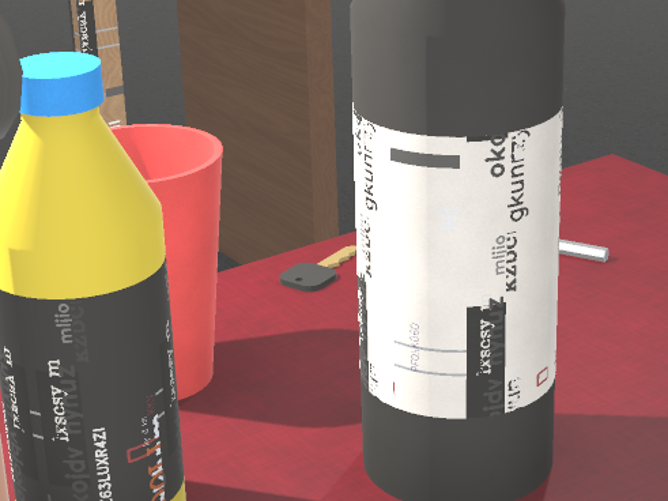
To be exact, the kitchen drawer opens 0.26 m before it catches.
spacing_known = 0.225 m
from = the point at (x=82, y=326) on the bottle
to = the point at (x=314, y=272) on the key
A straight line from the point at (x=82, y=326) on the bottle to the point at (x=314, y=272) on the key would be 0.225 m long.
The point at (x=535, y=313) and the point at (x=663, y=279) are 0.187 m apart.
